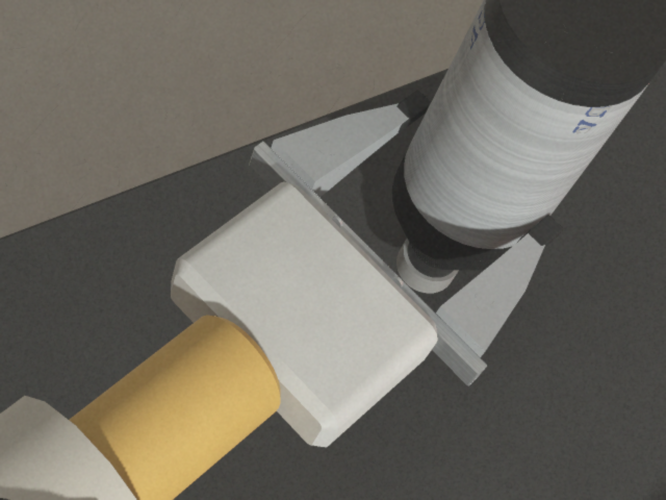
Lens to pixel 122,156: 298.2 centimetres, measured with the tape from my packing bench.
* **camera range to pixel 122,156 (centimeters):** 298.2
